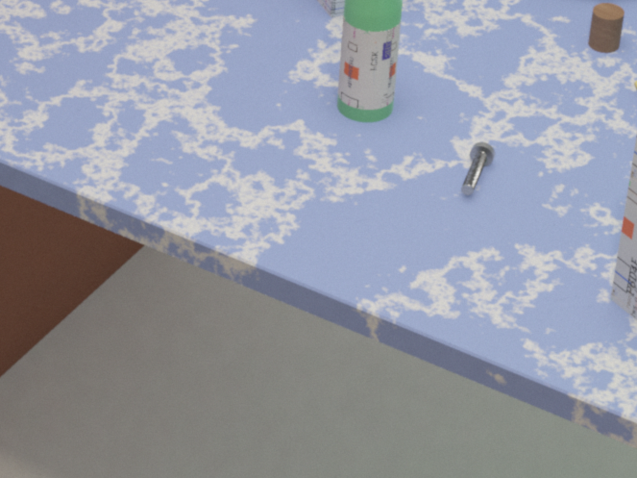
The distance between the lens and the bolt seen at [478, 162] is 2.3 m.
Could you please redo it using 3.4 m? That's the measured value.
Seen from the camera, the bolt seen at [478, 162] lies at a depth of 3.4 m.
